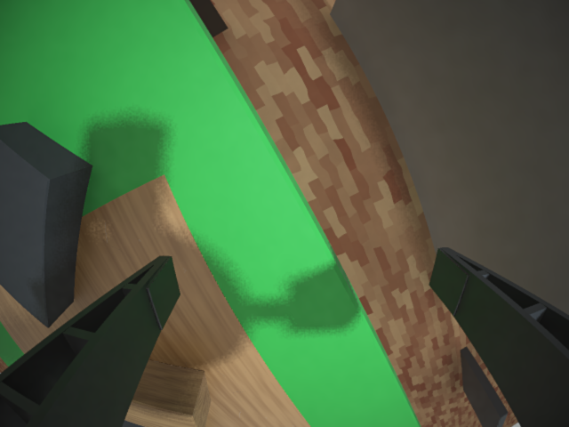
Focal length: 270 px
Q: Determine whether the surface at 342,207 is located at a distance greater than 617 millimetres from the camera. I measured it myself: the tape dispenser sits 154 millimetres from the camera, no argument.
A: yes
